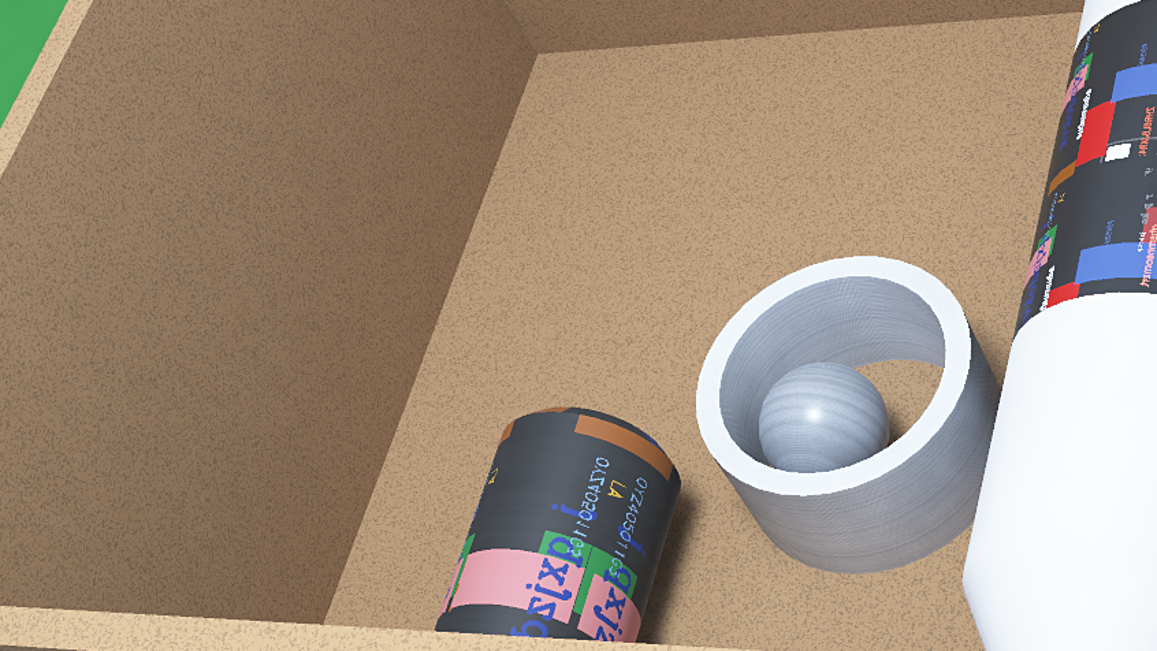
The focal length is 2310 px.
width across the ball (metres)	0.041
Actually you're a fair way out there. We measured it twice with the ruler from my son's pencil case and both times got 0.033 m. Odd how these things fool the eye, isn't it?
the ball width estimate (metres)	0.033
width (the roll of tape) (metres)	0.071
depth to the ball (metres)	0.586
